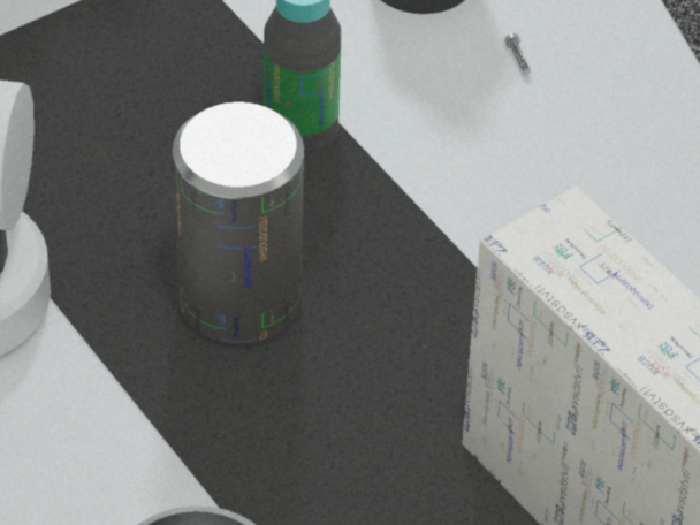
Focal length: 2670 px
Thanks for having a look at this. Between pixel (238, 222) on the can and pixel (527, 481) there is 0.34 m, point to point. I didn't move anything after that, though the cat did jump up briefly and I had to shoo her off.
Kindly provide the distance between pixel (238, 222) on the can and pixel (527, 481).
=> 0.34 m
